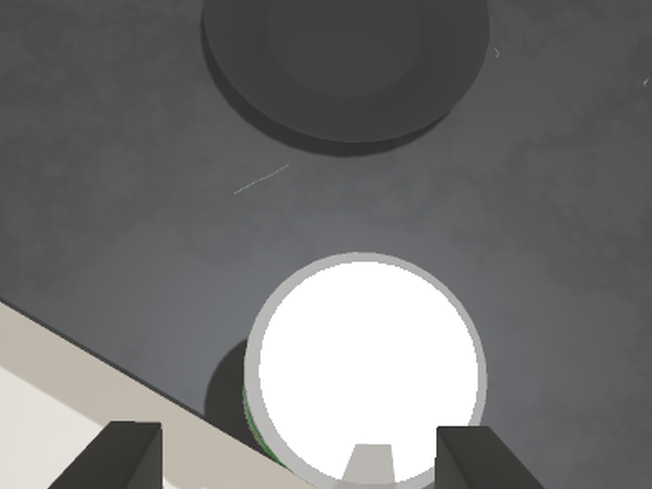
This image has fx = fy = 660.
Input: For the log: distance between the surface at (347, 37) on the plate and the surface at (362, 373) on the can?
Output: roughly 21.7 cm
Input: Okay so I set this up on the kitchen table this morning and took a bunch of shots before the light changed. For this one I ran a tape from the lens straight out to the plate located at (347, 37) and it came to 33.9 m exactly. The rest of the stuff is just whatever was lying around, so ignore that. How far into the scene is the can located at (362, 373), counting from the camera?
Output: 17.3 cm.
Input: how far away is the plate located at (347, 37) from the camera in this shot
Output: That 33.9 m doesn't fit this picture. I'd estimate 33.9 cm.
